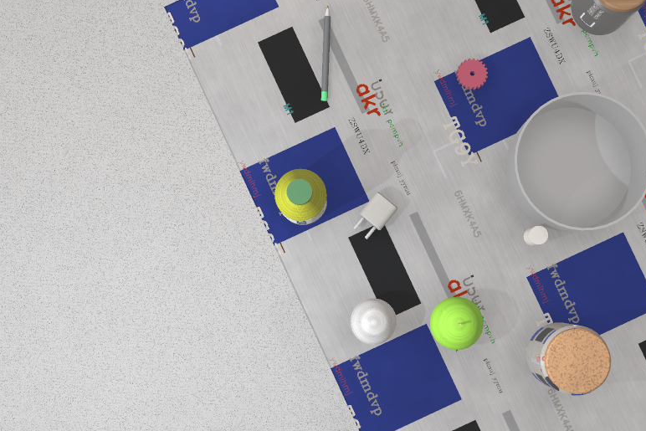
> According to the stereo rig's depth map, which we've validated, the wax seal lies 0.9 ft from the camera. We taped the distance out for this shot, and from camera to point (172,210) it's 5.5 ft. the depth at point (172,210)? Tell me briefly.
5.5 ft, going by the figure you gave.
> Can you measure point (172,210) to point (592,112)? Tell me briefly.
Straight line: 2.3 ft.
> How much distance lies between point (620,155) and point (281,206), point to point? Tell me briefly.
1.1 ft
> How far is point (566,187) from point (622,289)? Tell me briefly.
Straight line: 0.4 ft.
